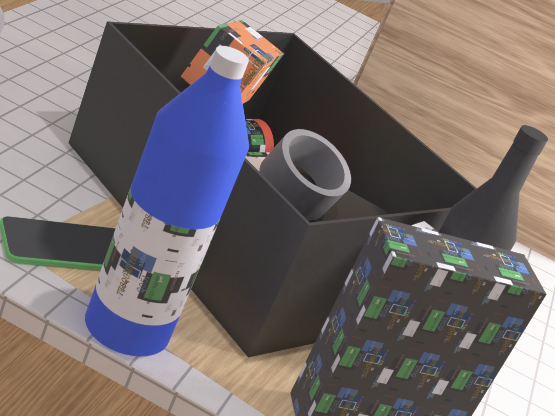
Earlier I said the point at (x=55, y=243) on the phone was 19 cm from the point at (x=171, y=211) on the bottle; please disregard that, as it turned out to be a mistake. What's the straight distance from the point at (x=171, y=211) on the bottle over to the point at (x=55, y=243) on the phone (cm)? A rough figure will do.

23

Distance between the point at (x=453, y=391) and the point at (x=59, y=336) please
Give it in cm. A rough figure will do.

38

